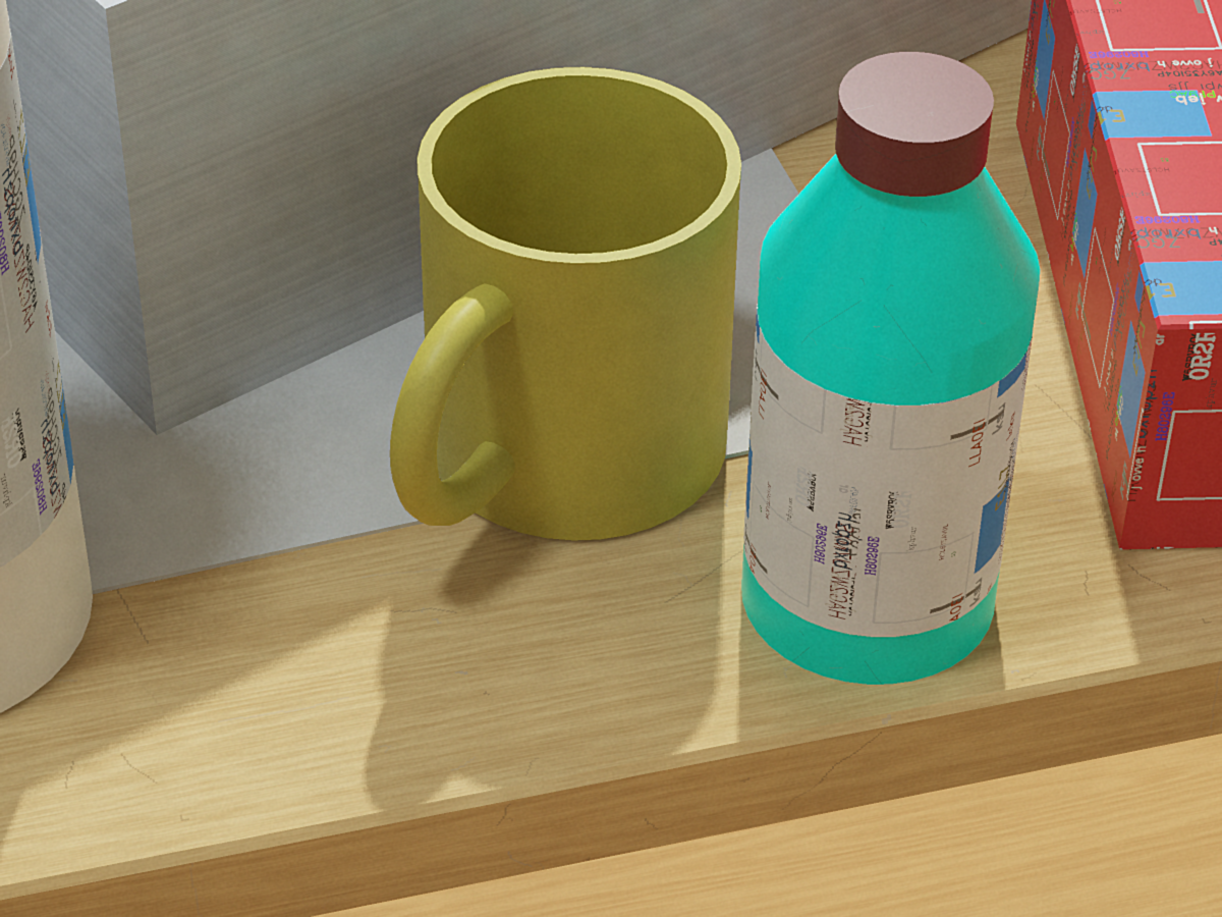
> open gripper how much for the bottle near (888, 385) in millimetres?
56mm wide.
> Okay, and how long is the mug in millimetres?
About 107mm.
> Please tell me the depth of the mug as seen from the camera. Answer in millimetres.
Close to 648mm.
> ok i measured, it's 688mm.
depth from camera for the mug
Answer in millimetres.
688mm from the camera.
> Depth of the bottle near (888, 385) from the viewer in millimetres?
The depth is 637mm.
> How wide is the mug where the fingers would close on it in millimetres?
73mm
